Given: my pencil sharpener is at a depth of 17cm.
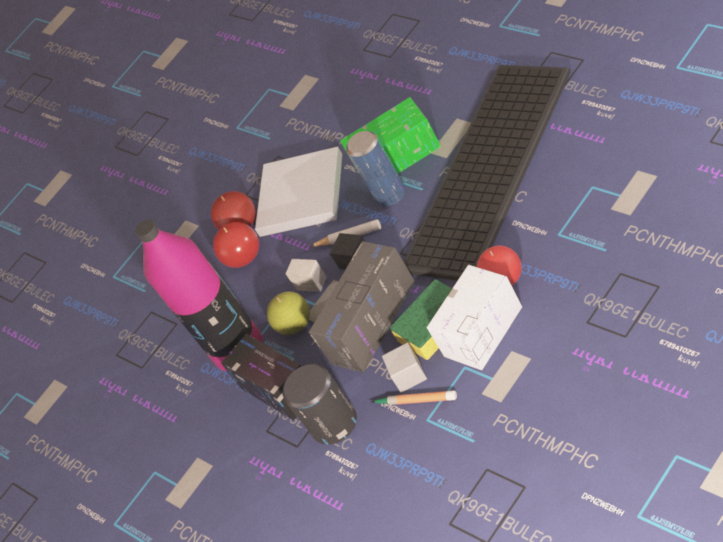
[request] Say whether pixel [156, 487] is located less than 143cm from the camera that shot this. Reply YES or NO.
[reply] NO
